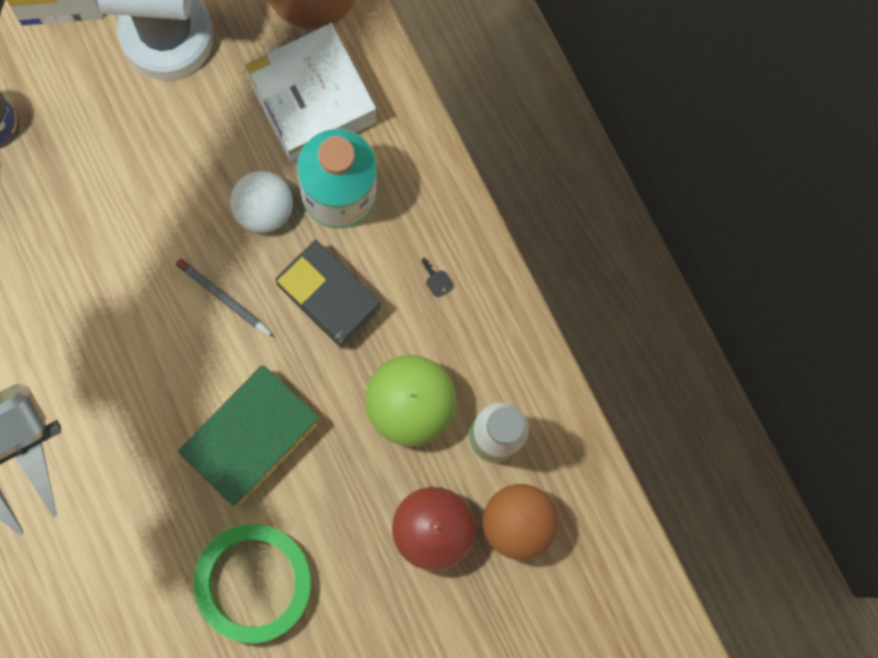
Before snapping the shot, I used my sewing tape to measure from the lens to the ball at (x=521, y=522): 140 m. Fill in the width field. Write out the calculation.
140 m can't be right, so I'll go by the picture.
Depth ≈ 143.8 cm
Edge pixels: (483, 521), (558, 521)
Apparent size = 558 − 483 = 75 px
Focal length ≈ 1660 px
Real size = depth × apparent size ÷ focal length = 143.8 × 75 ÷ 1660 = 6.5 cm
